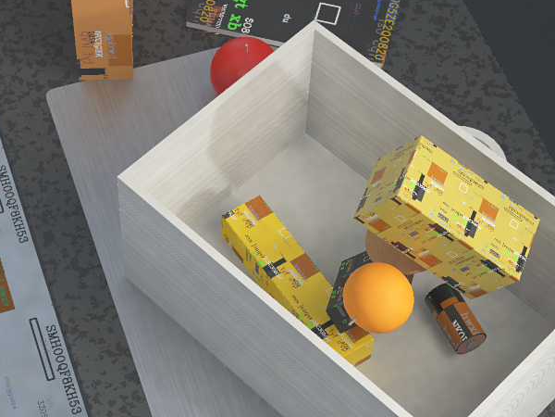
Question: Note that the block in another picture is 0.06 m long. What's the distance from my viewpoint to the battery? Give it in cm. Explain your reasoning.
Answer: Real size ≈ 6.7 cm
Opposite edges: (436, 288), (474, 349)
Size in pixels = sqrt((474 - 436)^2 + (349 - 288)^2) = 72 px
Focal length ≈ 1580 px
Distance from the camera = focal length * real size / size in pixels = 1580 * 6.7 / 72 = 147.0 cm
